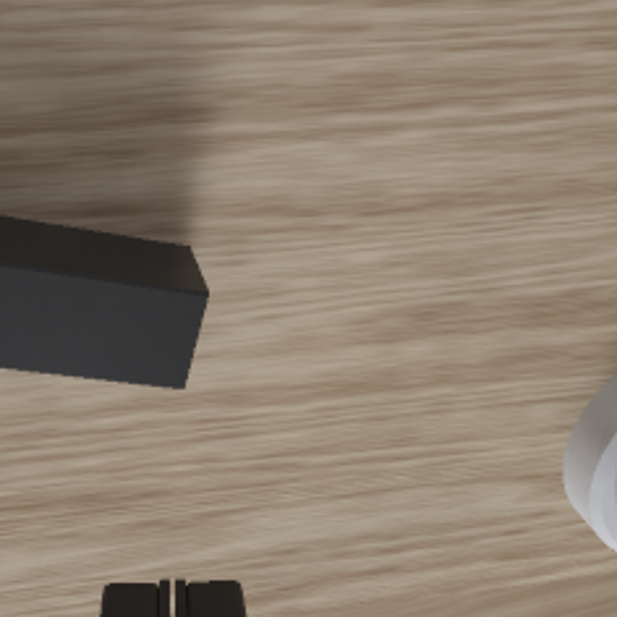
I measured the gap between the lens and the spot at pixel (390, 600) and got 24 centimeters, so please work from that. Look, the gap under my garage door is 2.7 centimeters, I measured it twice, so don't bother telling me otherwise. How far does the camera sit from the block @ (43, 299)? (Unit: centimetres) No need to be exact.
15
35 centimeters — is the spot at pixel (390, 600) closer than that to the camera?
Yes
